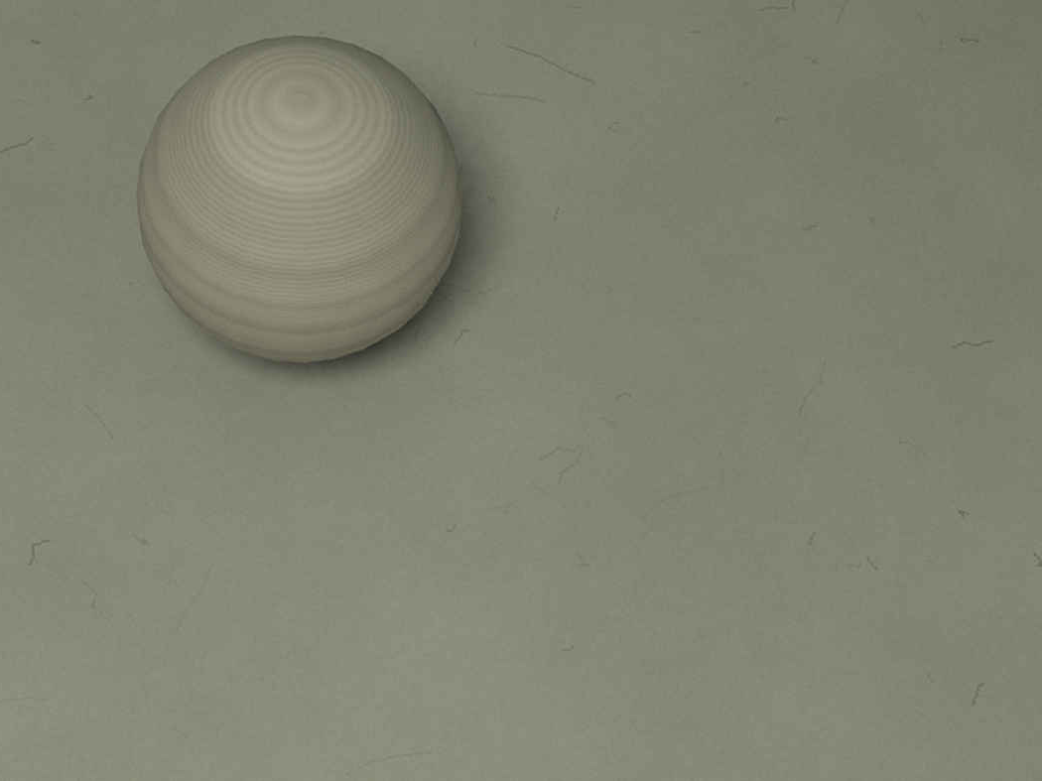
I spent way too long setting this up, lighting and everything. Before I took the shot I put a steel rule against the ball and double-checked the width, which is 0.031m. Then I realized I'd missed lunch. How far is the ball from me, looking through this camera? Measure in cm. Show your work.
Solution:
Real size = 3.1 cm (as stated)
Opposite edges: (137, 198), (460, 198)
Apparent size = 460 - 137 = 323 px
Focal length ≈ 2430 px
Depth = focal length · real size / apparent size = 2430 · 3.1 / 323 = 23.3 cm
